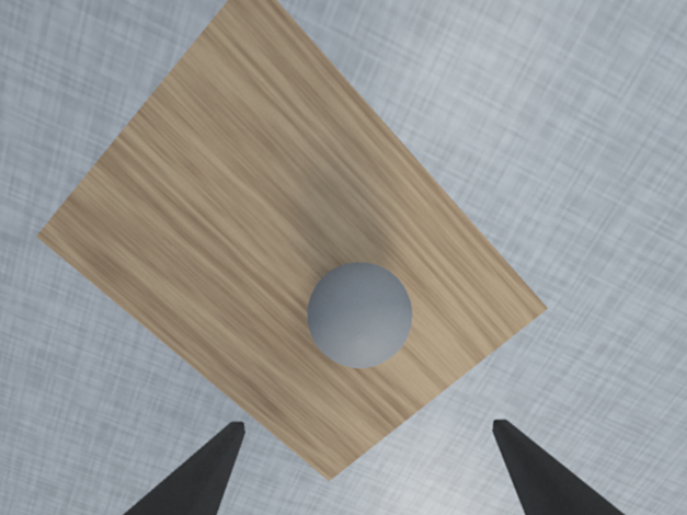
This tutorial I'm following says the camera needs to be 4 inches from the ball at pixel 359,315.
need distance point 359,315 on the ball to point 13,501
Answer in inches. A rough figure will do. 15 inches.
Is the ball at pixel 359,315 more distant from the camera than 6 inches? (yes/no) Yes.
